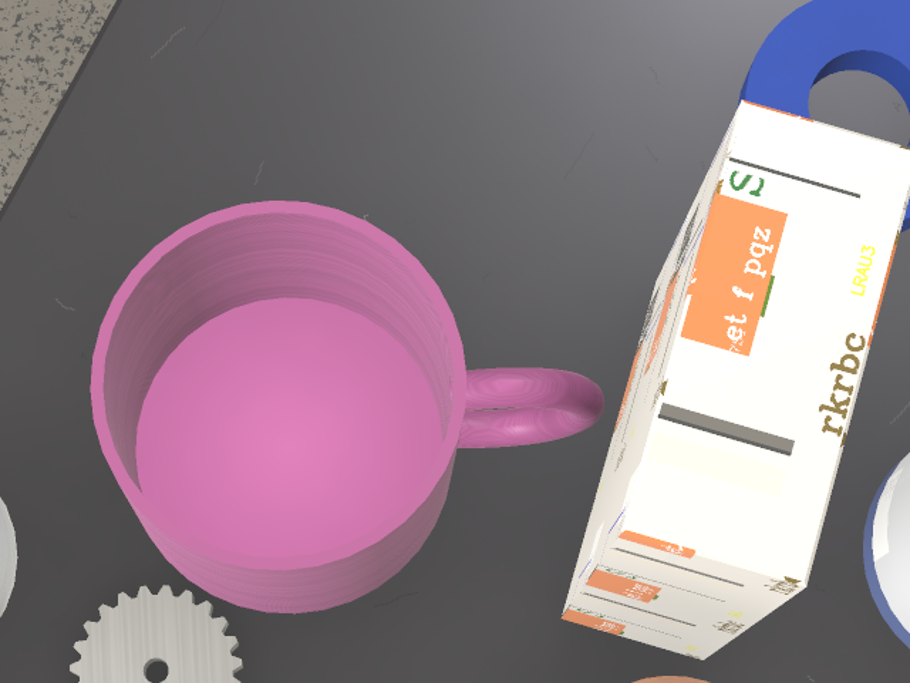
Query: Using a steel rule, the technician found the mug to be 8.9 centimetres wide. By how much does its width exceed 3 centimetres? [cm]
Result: 5.9 centimetres
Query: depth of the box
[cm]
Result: About 58.2 centimetres
